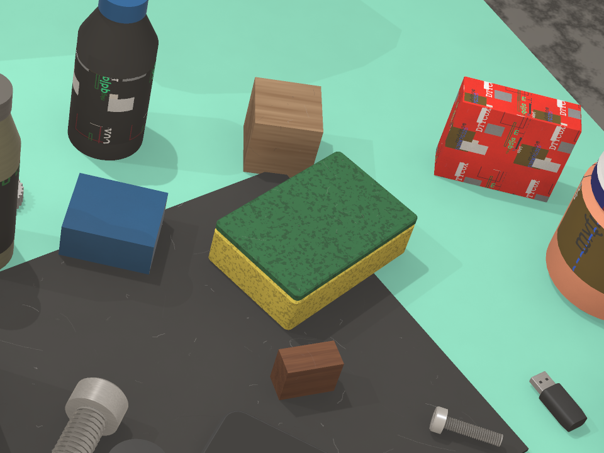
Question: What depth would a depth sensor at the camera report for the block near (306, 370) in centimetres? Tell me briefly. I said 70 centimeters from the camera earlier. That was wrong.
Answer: The block near (306, 370) sits about 76.2 centimeters away.

